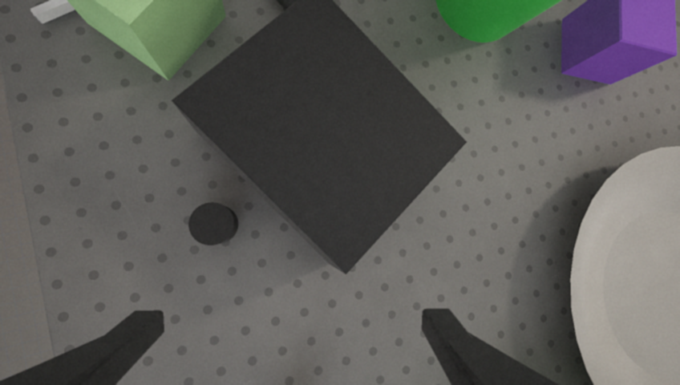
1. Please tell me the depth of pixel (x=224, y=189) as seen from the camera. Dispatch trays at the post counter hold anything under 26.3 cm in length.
18.4 cm.
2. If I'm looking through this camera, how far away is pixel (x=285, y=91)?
14.8 cm.
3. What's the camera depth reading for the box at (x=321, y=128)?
15 cm.
